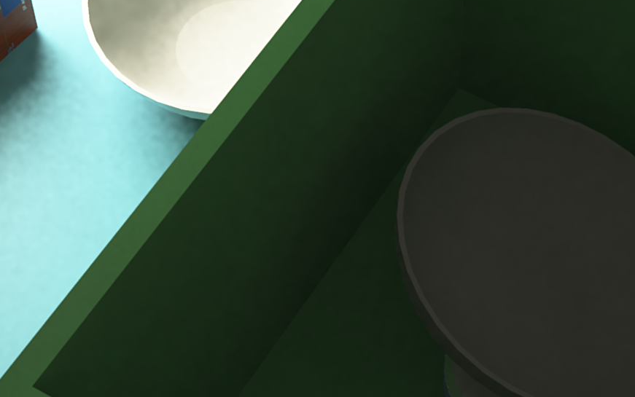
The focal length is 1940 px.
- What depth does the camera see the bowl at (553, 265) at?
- I'd estimate 102.4 cm.
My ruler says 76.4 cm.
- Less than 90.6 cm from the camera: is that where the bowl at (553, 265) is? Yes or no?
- yes
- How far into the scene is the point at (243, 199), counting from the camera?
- 68.3 cm.
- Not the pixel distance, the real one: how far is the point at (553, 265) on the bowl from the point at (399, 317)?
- Straight line: 7 cm.
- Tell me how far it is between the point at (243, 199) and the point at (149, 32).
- Straight line: 21 cm.
